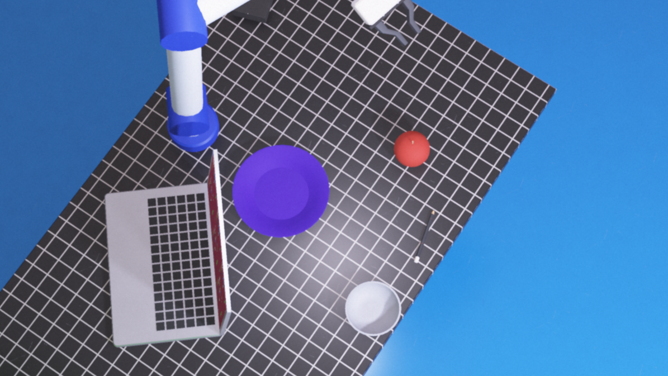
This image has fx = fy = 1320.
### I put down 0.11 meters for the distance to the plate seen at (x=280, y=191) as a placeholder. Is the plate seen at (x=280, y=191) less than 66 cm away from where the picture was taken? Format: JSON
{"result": false}

